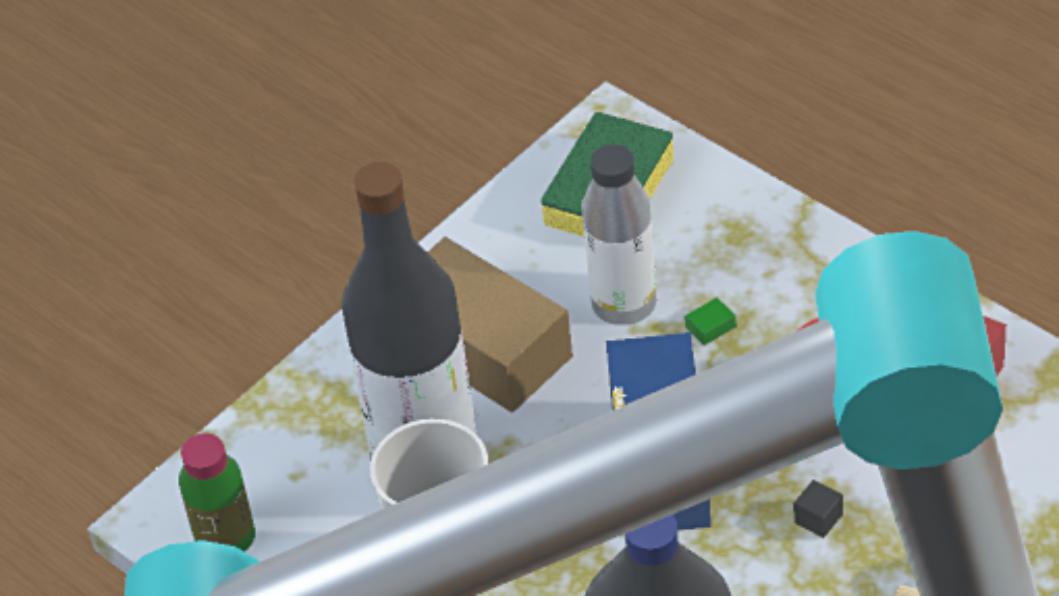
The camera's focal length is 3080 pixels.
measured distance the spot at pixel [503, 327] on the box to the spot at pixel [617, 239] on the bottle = 10 centimeters
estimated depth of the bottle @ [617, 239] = 217 centimeters
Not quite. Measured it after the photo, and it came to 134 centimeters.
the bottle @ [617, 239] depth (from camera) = 134 centimeters
